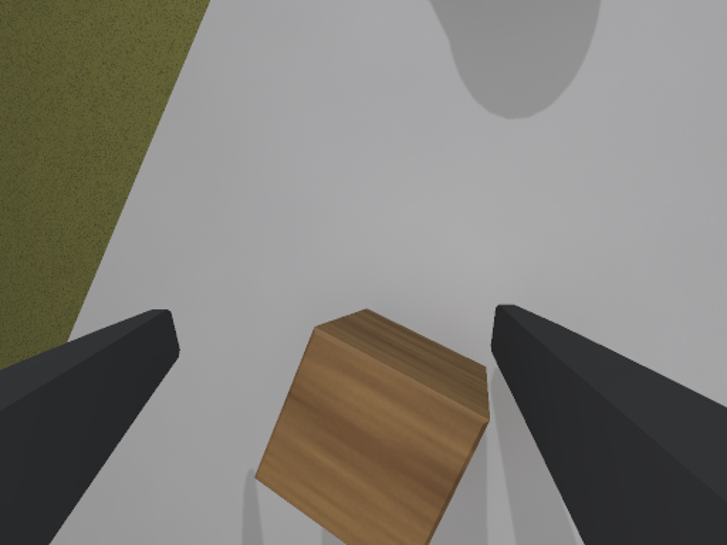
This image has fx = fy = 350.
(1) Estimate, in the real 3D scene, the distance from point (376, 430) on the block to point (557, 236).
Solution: 79 millimetres.
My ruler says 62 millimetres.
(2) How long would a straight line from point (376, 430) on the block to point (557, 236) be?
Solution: 62 millimetres.
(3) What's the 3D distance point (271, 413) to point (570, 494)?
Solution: 84 millimetres.
